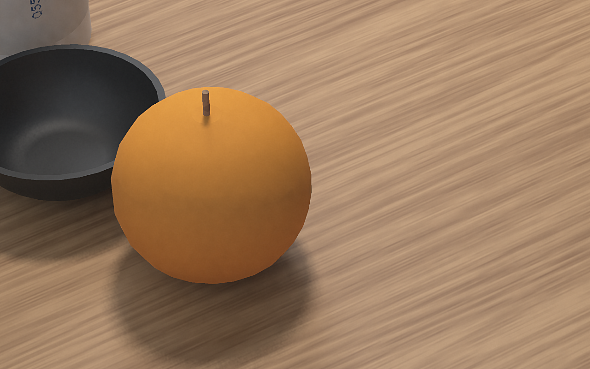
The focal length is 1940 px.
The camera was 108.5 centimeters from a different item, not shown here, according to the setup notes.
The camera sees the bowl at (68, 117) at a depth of 79 centimeters.
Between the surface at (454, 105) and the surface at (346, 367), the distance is 15.4 centimeters.
